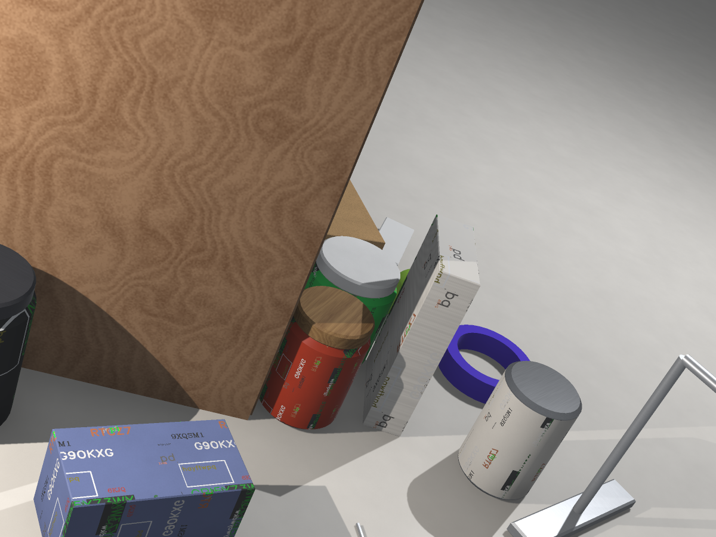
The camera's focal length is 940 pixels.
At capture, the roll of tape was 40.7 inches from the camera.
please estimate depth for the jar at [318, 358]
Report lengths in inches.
30.7 inches
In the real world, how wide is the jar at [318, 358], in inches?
2.7 inches
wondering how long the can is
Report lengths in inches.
5 inches
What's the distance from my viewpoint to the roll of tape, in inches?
40.7 inches
